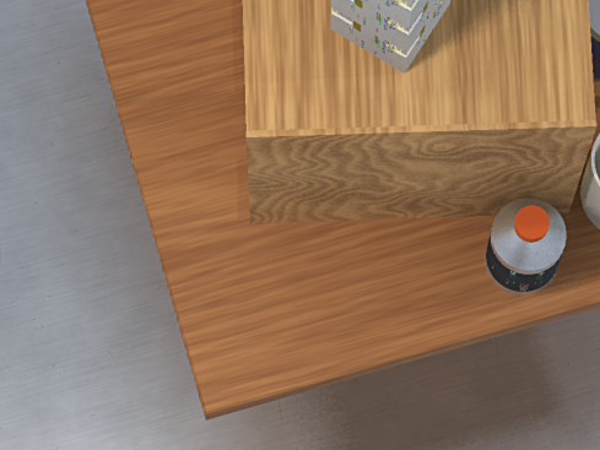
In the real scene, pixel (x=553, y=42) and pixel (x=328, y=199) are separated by 0.3 meters, point to point.
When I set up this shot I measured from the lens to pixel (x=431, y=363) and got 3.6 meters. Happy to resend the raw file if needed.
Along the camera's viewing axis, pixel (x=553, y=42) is 2.7 meters out.
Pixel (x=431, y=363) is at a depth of 3.6 meters.
